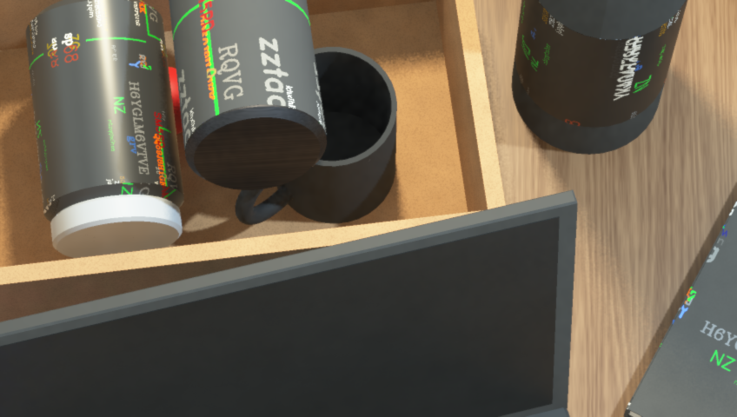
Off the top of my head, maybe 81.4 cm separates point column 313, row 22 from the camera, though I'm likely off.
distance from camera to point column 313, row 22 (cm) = 139.4
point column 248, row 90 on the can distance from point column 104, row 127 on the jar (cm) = 10.3
